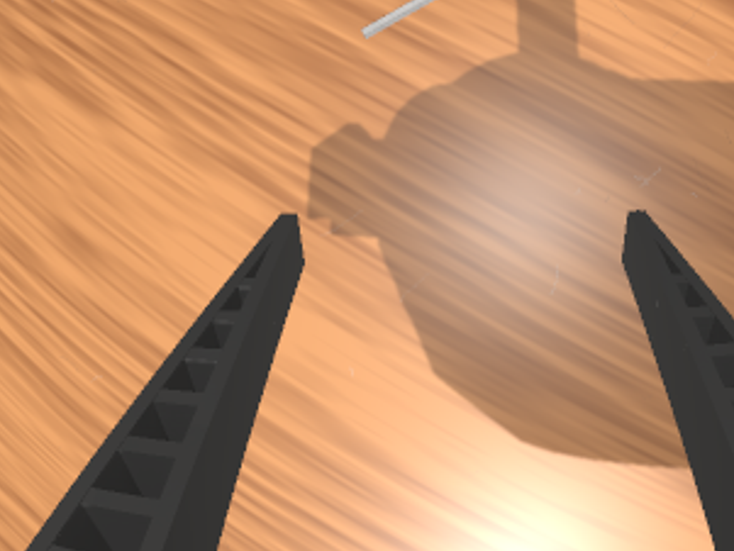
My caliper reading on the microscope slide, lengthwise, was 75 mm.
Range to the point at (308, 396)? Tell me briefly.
It's about 172 mm away.
